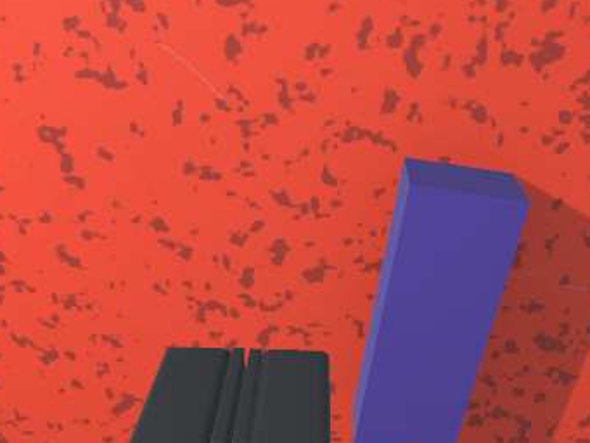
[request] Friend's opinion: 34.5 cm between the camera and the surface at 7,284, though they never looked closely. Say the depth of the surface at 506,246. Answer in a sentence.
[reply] The camera is separated from the surface at 506,246 by 15.9 cm.
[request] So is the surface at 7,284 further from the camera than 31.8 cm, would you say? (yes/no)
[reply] No.
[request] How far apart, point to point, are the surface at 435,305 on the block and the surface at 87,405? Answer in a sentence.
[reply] Between the surface at 435,305 on the block and the surface at 87,405, the distance is 12.3 cm.
